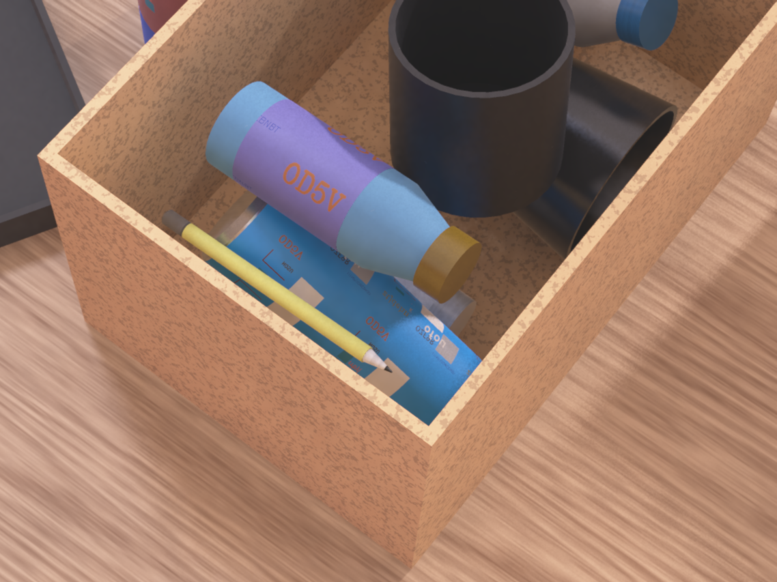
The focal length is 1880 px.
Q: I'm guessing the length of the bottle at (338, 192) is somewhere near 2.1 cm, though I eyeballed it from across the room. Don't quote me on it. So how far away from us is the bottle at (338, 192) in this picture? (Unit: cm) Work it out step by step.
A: Actual size ≈ 12.5 cm
Opposite edges: (221, 112), (466, 278)
Apparent size = √((466 - 221)² + (278 - 112)²) = 296 px
Distance from the camera = focal length · actual size / apparent size = 1880 · 12.5 / 296 = 79.4 cm
